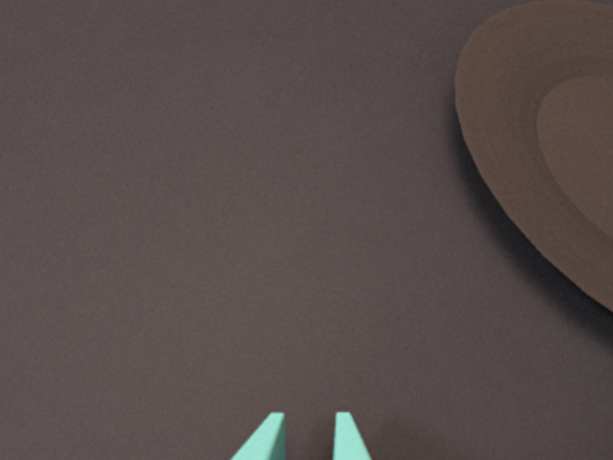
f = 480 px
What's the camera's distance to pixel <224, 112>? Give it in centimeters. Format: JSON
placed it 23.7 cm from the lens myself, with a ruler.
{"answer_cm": 23.7}
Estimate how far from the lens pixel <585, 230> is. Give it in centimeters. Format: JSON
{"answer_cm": 21.3}
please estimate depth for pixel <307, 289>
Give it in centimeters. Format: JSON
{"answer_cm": 19.1}
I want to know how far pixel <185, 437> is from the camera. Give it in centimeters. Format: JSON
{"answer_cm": 15.7}
